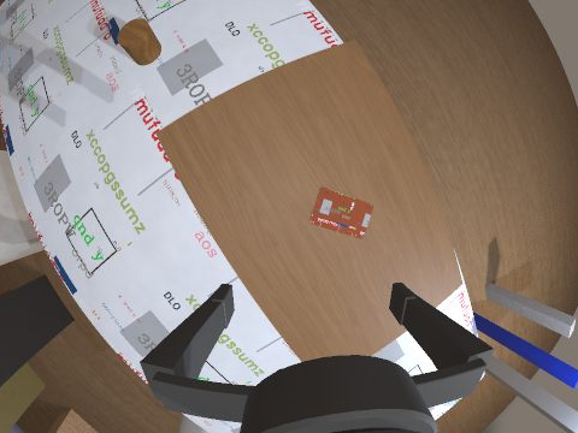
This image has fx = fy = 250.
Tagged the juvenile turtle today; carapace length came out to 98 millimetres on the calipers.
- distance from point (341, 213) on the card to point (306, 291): 125 millimetres
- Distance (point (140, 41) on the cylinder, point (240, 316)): 410 millimetres
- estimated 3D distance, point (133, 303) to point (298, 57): 448 millimetres
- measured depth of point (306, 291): 359 millimetres
